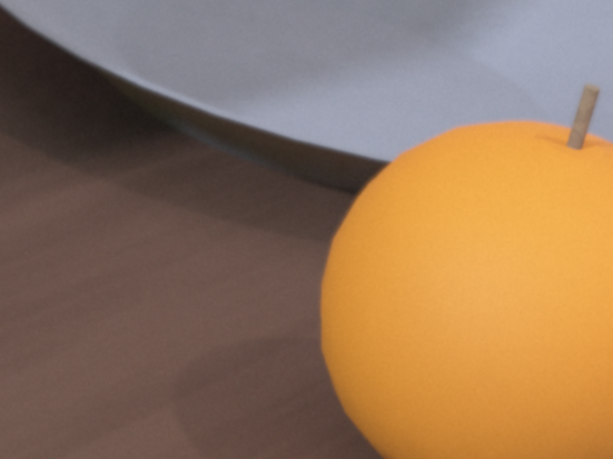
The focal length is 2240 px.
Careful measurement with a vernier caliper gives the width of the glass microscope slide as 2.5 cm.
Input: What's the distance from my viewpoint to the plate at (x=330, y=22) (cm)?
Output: 55.9 centimetres.
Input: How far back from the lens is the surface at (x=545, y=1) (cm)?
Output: 57.4 centimetres.
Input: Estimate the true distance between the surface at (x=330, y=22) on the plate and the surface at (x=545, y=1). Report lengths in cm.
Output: 5.8 centimetres.
